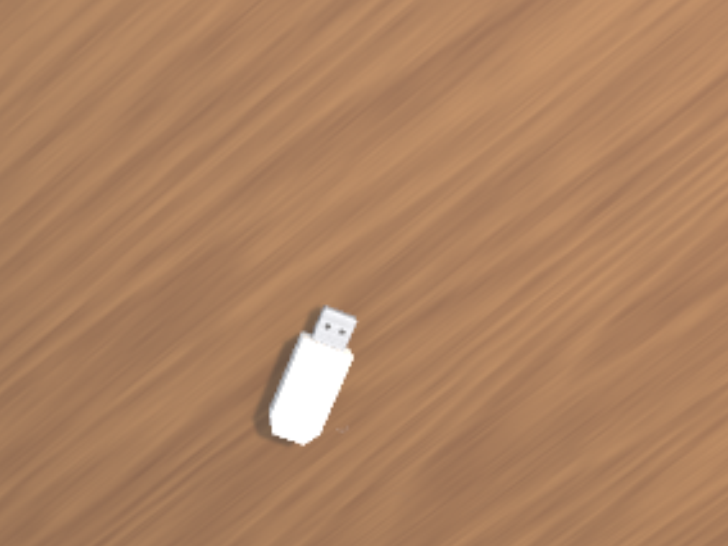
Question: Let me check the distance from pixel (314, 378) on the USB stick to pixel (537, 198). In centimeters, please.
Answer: About 9.7cm.

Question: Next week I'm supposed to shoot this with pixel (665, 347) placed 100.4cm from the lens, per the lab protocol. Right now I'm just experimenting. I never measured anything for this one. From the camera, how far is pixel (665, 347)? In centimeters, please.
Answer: About 35.3cm.

